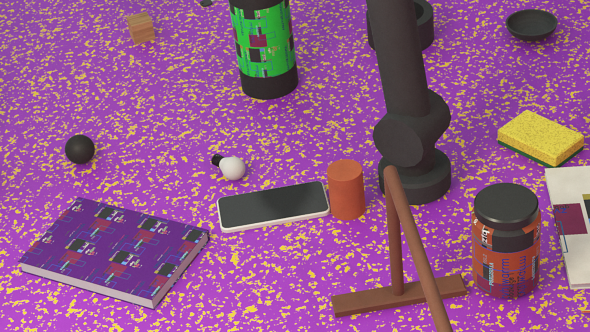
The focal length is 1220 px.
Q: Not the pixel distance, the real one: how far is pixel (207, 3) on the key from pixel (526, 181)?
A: About 0.72m
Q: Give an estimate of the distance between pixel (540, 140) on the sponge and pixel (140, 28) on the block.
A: About 0.7m
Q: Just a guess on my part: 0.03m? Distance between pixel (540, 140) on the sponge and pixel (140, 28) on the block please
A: About 0.7m
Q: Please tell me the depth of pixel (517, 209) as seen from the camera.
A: About 1.39m
